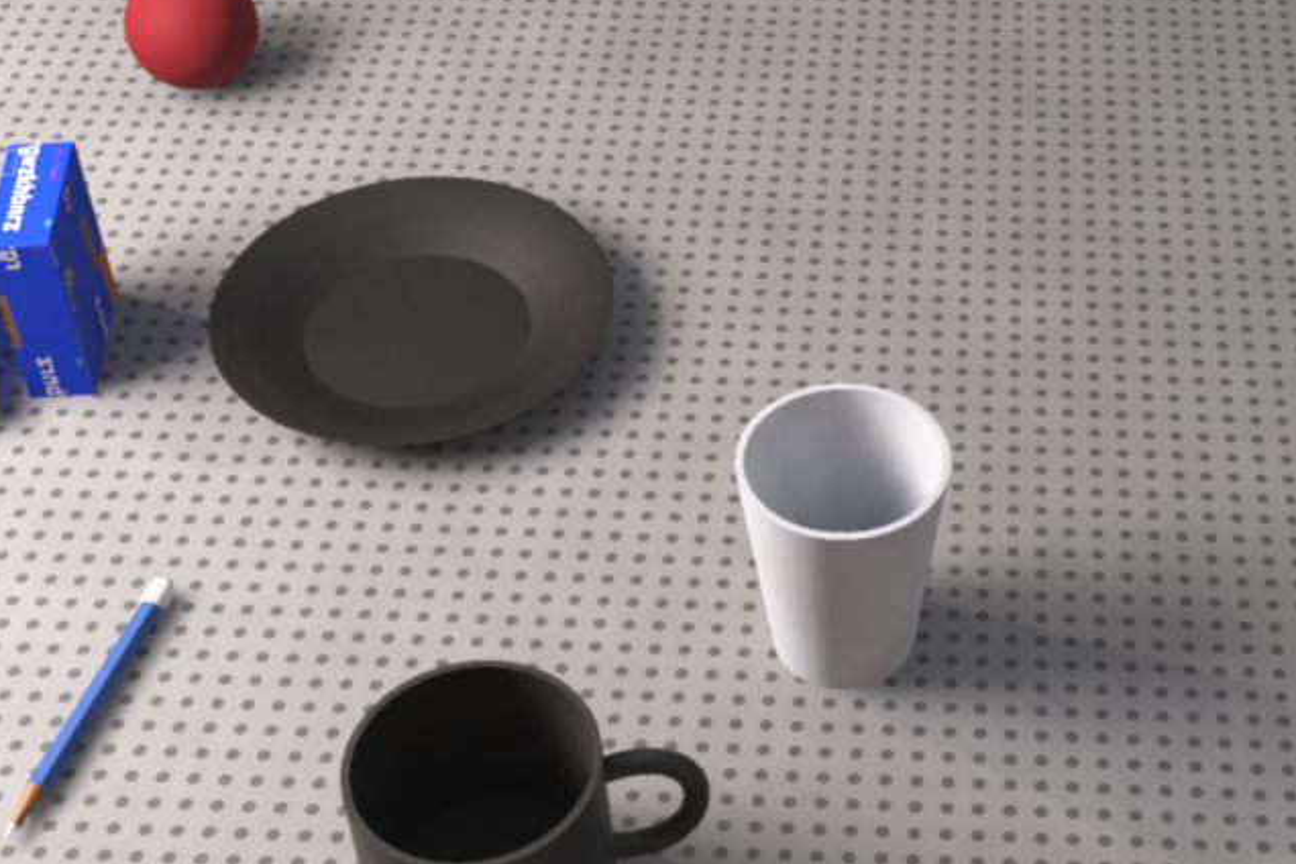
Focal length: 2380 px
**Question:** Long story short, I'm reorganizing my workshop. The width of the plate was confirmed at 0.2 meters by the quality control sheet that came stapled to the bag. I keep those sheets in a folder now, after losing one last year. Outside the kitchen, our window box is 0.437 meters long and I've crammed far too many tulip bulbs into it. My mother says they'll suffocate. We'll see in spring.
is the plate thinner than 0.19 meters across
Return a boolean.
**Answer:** False

